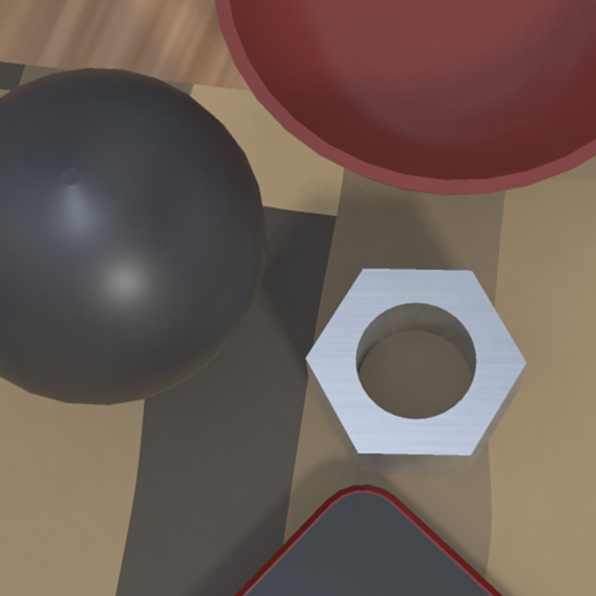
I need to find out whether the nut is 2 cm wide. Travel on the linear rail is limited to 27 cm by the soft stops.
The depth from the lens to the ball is 34 cm.
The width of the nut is 4 cm.
